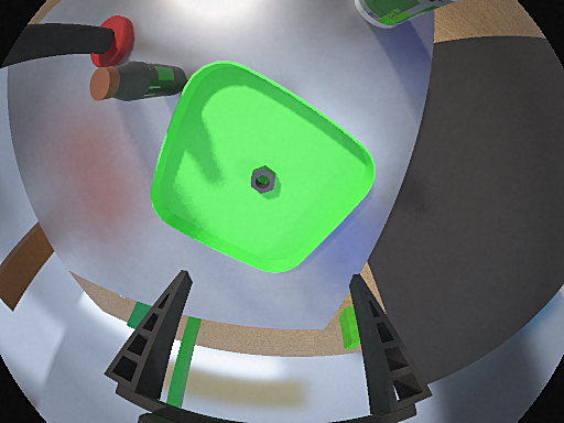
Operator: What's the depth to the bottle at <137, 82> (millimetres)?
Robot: 117
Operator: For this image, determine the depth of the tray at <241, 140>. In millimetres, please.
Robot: 248
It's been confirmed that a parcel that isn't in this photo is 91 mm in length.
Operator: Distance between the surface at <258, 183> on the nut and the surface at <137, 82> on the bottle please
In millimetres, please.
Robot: 203
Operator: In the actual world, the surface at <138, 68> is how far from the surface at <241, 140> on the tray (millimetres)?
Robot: 161
